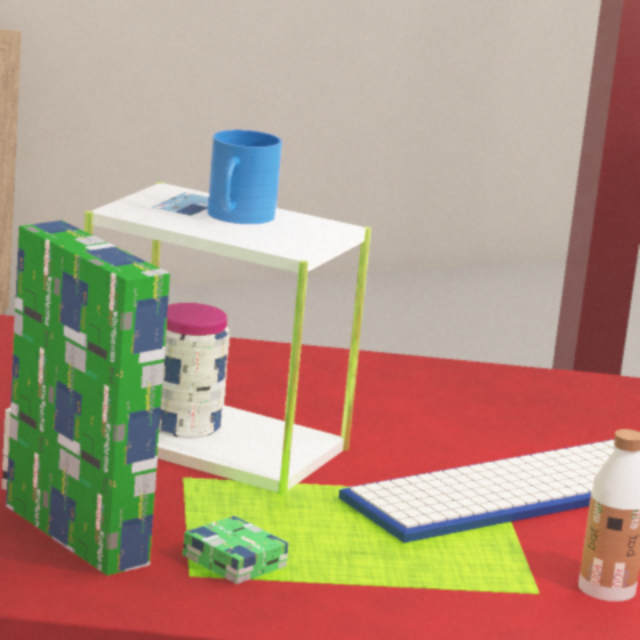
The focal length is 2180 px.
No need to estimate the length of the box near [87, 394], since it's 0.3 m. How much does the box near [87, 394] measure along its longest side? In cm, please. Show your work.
Real span ≈ 30.0 cm (given)
So the length is 30.0 cm.
